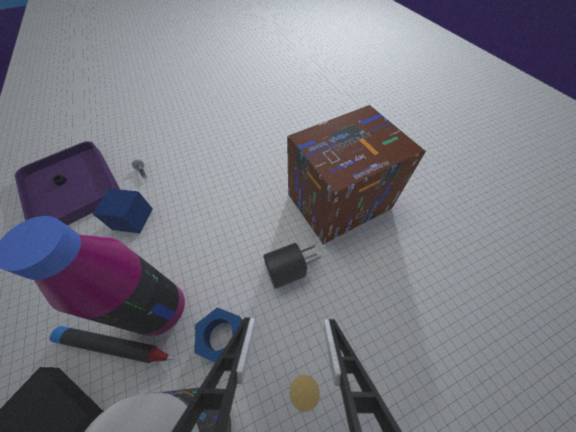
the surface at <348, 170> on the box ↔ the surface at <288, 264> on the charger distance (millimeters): 97
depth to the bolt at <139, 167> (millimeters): 330
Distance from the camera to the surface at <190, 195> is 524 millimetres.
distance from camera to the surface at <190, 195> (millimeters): 524
